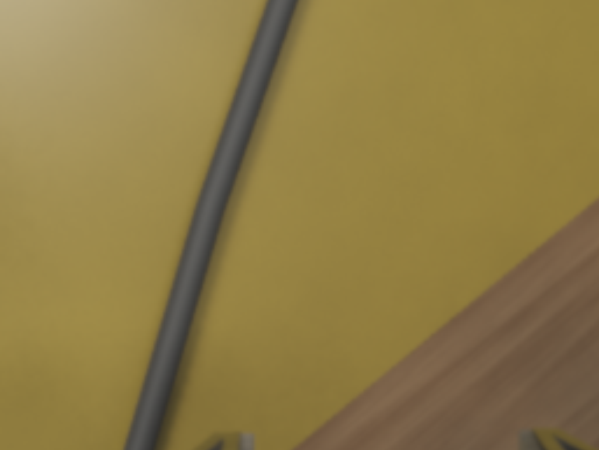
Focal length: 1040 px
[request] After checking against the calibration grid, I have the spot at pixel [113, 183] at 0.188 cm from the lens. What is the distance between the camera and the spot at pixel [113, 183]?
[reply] I think there's been a mix-up: it looks like 0.188 metres, not 0.188 cm.
